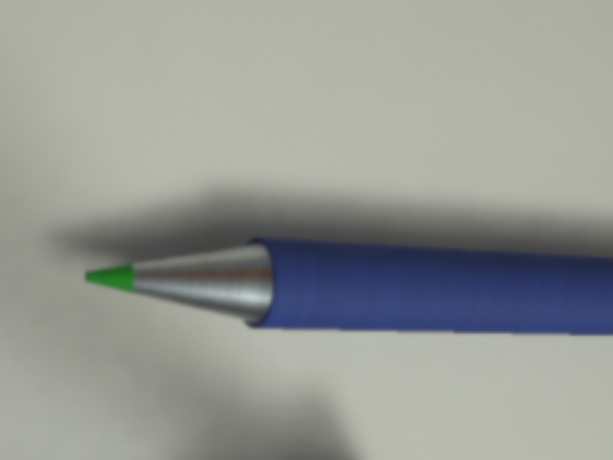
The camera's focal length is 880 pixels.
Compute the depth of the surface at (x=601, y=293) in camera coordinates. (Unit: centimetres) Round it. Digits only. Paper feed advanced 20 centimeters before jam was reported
16

